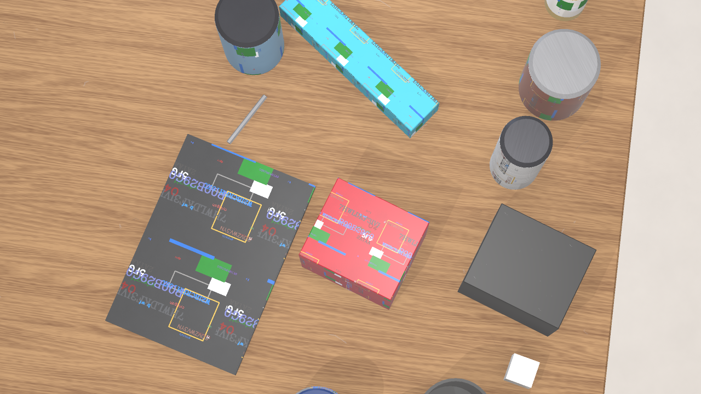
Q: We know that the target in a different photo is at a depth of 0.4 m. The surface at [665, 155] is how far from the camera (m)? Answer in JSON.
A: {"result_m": 2.65}
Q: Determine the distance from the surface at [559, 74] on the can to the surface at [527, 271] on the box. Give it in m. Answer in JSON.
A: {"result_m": 0.2}
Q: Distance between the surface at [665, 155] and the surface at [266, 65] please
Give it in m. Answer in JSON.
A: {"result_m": 1.15}
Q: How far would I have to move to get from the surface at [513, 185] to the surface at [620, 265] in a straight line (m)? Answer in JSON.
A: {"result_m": 1.01}
